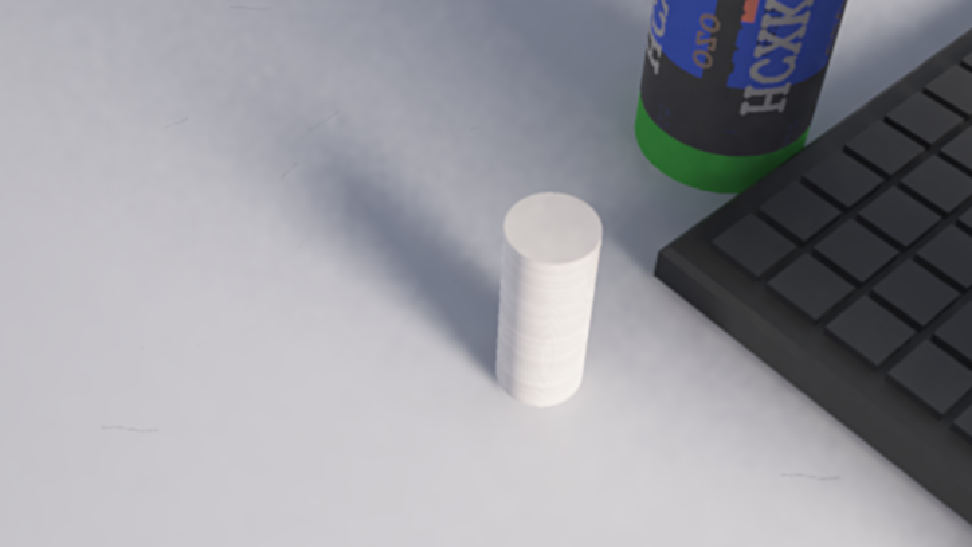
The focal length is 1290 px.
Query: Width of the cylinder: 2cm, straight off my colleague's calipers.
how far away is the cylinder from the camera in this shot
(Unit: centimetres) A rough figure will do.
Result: 28cm.
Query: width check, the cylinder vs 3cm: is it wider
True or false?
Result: false
